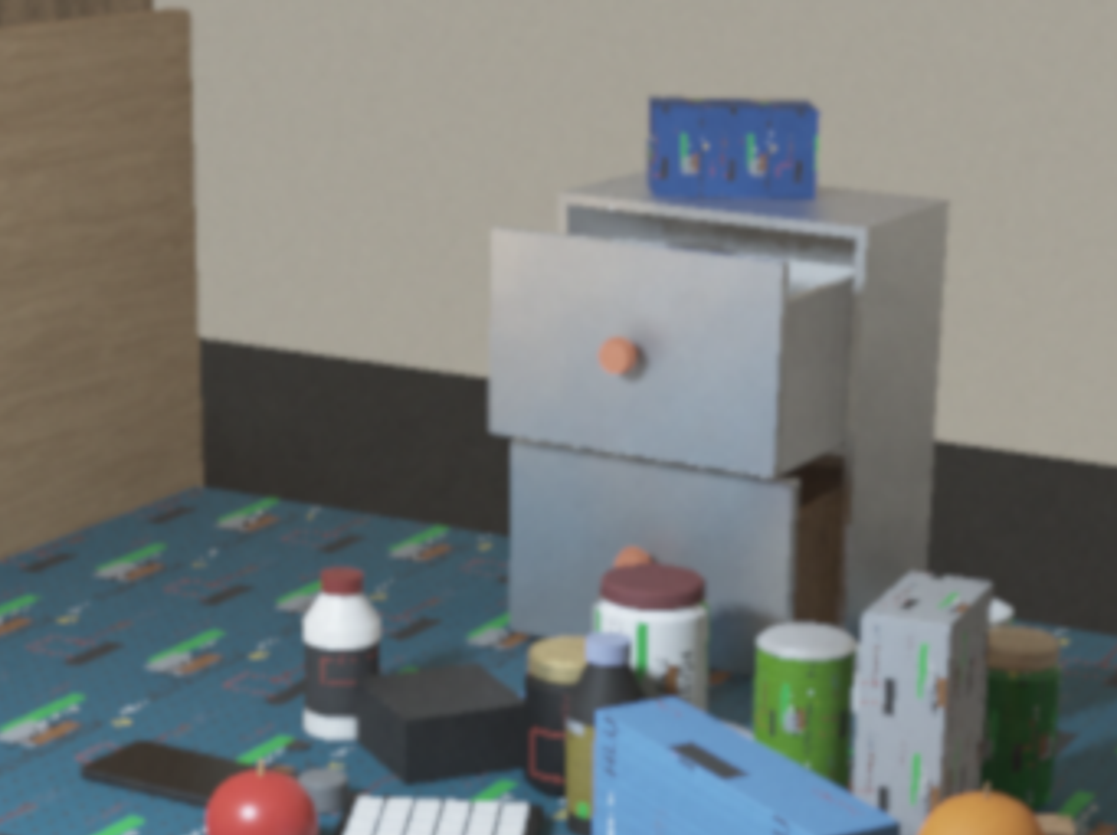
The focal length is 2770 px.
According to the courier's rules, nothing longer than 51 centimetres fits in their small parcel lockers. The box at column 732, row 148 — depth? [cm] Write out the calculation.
Real size ≈ 7.5 cm
Opposite edges: (731, 198), (733, 99)
Size in the image = sqrt((733 - 731)^2 + (198 - 99)^2) = 99 px
Depth = focal length * real size / size in the image = 2770 * 7.5 / 99 = 209.8 cm
